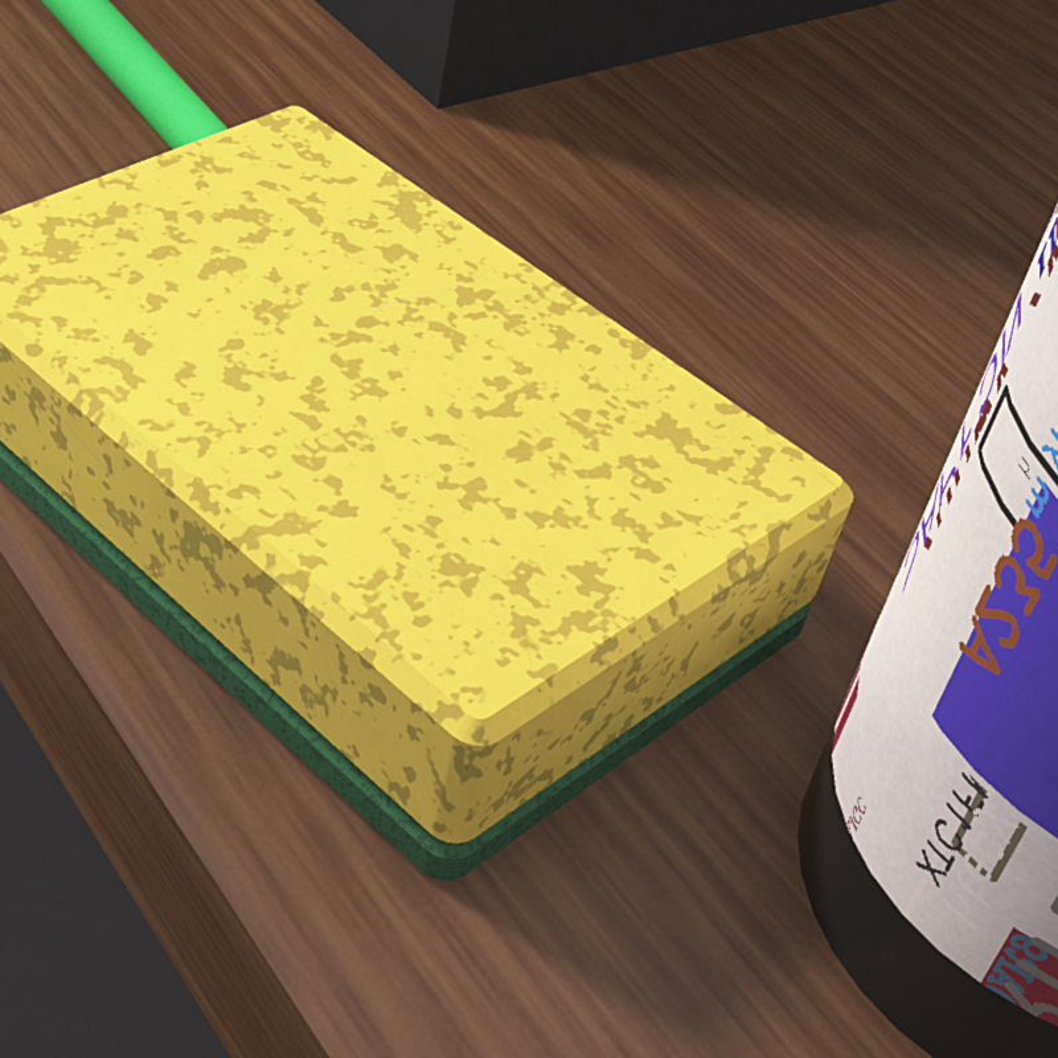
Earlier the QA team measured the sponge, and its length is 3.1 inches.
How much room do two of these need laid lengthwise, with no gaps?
6.2 inches
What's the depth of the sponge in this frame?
6.6 inches
